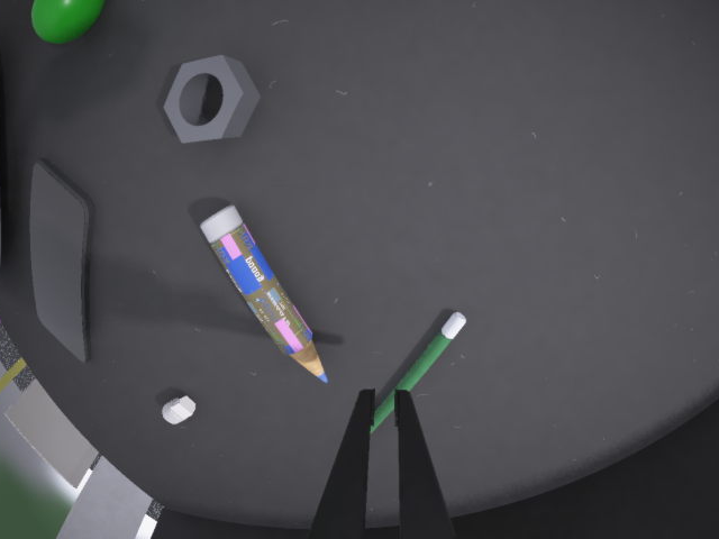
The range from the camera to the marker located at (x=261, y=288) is 128 mm.
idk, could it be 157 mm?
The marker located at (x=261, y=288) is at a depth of 128 mm.
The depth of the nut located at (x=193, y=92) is 102 mm.
